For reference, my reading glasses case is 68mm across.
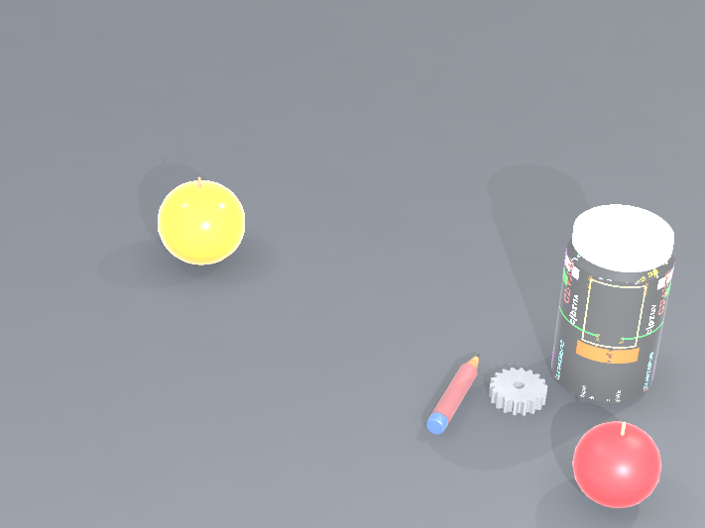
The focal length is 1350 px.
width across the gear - 43mm
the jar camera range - 996mm
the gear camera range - 1046mm
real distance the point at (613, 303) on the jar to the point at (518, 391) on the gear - 107mm
